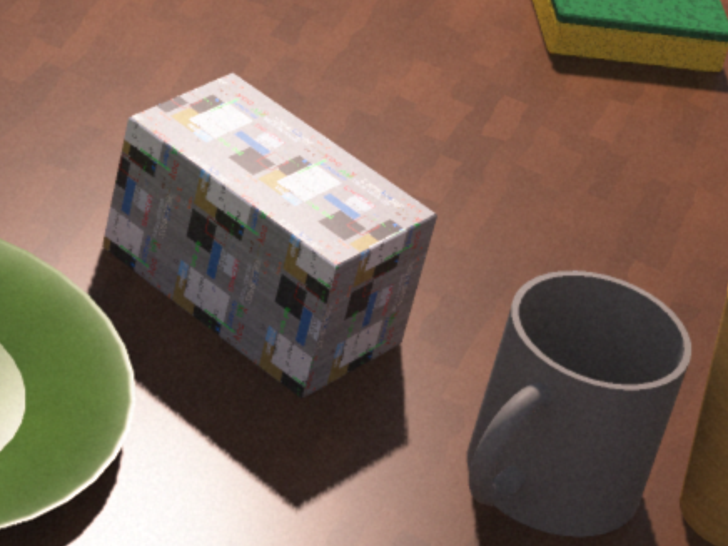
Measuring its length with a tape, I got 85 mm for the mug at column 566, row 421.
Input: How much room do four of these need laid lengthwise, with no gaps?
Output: 340 mm.
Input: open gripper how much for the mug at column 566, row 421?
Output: Roughly 57 mm.
